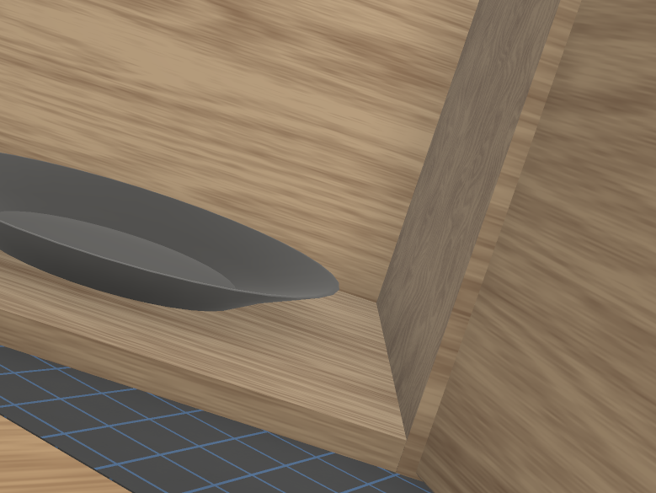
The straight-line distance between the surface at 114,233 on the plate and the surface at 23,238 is 14.8 cm.
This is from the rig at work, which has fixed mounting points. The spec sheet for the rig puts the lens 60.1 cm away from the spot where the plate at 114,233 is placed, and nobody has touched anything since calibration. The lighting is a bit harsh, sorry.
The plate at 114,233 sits 60.1 cm from the camera.
